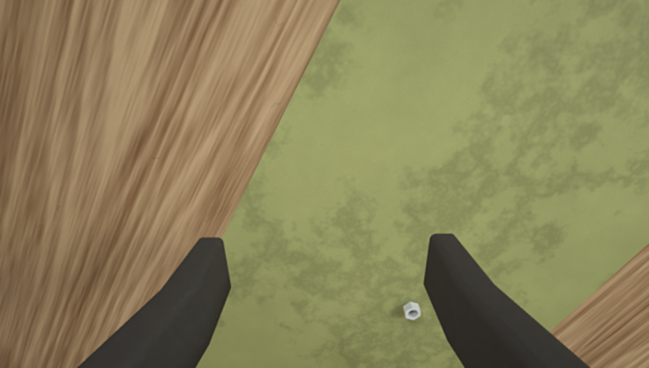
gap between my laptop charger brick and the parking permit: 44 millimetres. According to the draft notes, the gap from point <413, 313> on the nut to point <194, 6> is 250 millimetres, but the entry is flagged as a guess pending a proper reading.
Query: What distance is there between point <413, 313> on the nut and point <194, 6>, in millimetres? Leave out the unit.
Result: 209
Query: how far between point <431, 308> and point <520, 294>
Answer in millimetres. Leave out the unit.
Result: 59
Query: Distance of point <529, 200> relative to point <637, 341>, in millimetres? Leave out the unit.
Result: 163
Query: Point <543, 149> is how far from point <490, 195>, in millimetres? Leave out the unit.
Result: 34
